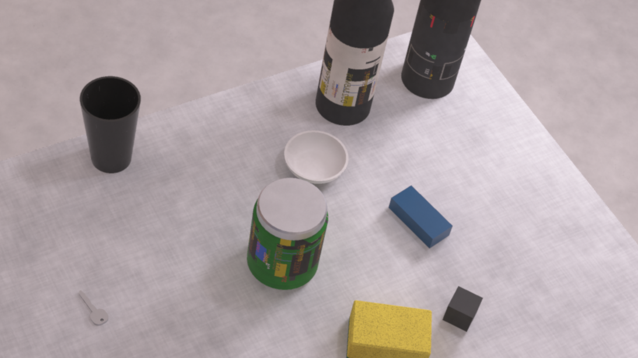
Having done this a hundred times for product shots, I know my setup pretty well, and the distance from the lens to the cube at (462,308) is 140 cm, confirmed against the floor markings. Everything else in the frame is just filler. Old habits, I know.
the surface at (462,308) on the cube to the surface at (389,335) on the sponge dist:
10 cm
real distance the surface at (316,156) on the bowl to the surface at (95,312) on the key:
35 cm
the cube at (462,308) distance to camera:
140 cm
